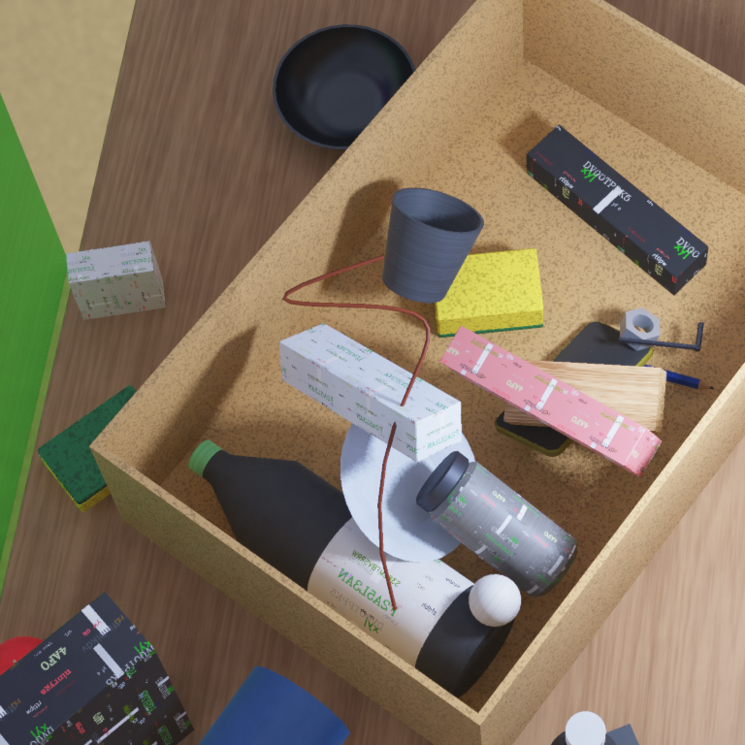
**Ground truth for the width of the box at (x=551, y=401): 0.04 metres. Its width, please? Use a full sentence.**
Measured across, the box at (x=551, y=401) comes to 0.04 metres.

